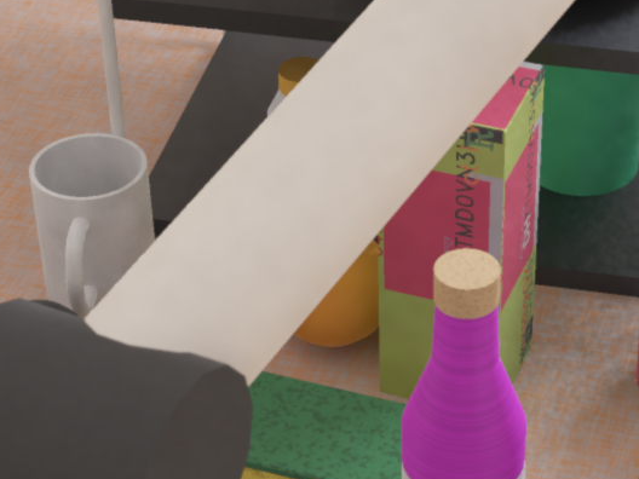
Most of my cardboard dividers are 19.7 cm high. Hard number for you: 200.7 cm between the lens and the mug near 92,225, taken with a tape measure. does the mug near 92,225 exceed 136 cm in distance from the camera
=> Yes.
